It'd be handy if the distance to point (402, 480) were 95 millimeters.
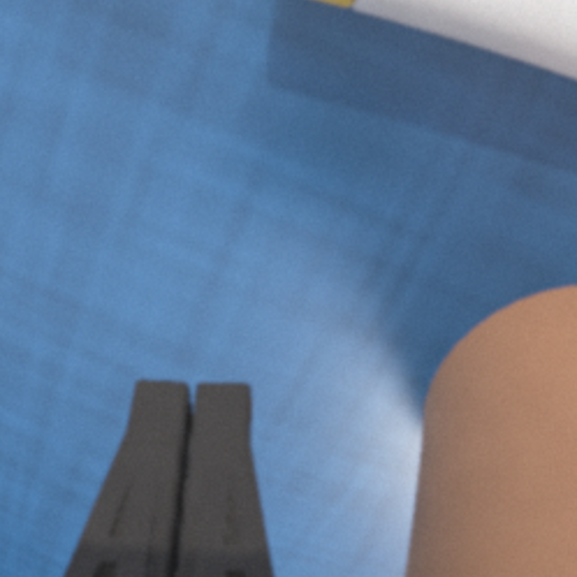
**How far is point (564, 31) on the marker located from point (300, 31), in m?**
0.045

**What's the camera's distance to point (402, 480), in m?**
0.156

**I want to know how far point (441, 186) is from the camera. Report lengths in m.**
0.118

